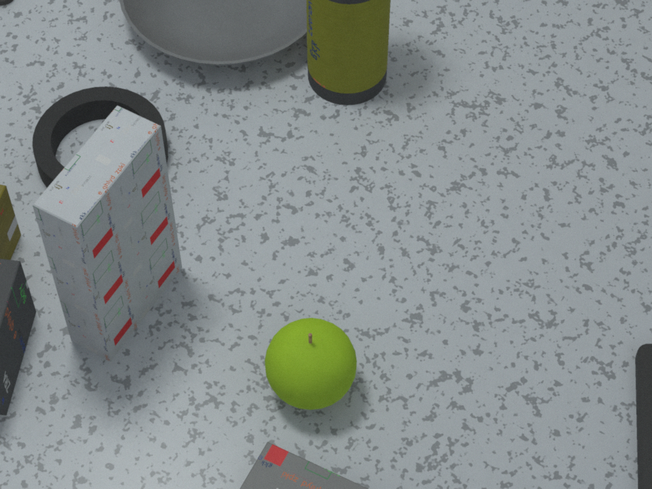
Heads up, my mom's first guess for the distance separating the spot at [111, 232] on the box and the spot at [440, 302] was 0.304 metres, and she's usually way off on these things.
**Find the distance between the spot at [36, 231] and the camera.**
1.123 metres

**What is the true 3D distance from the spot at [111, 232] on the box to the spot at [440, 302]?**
0.264 metres

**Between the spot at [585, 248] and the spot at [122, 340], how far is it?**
0.358 metres

